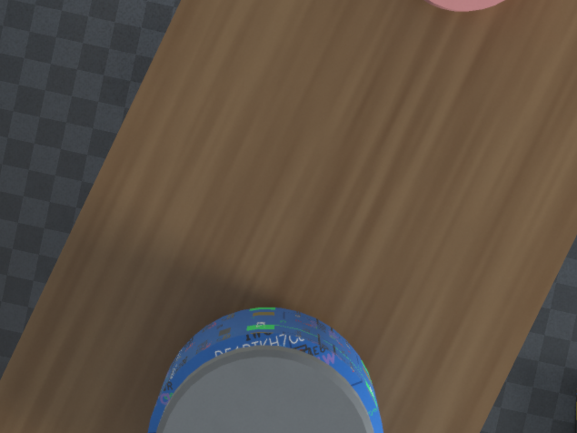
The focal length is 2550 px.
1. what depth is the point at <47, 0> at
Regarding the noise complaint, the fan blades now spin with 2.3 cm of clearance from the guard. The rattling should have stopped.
140.5 cm
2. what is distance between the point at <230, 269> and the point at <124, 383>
5.4 cm
